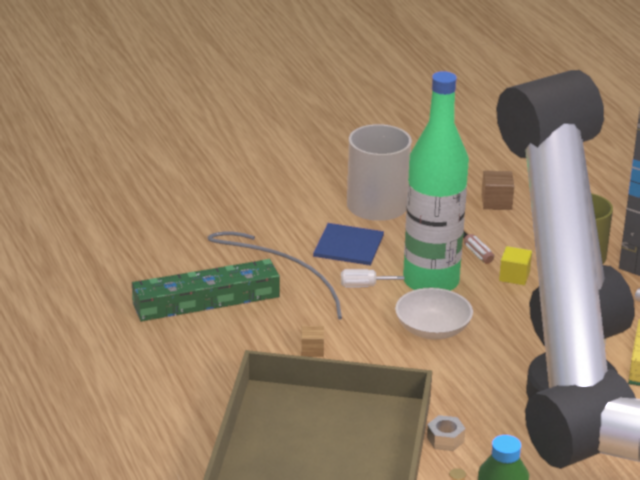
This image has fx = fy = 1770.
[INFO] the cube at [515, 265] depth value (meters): 2.3
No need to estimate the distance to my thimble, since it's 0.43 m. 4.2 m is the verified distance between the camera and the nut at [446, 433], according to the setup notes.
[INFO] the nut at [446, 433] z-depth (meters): 4.2
